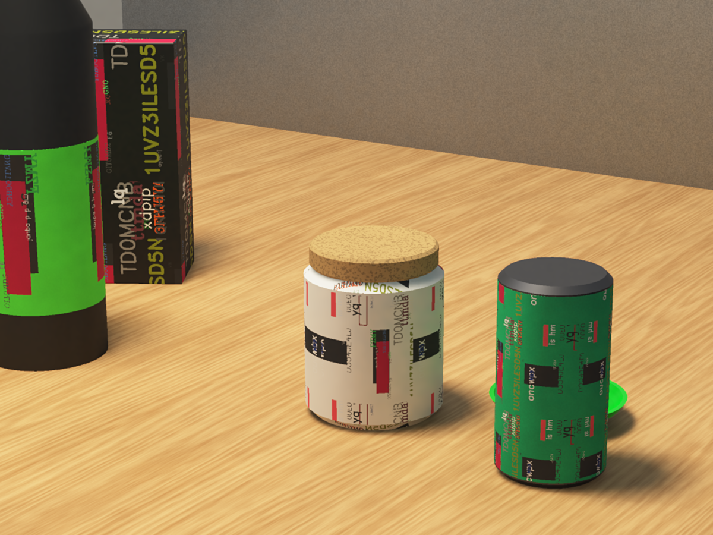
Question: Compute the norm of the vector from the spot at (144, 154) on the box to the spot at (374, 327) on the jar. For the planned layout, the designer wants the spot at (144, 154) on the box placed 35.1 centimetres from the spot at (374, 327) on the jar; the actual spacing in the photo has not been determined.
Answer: 36.2 centimetres.

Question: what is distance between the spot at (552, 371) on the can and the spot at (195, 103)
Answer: 109.1 centimetres.

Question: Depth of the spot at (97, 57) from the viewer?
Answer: 133.3 centimetres.

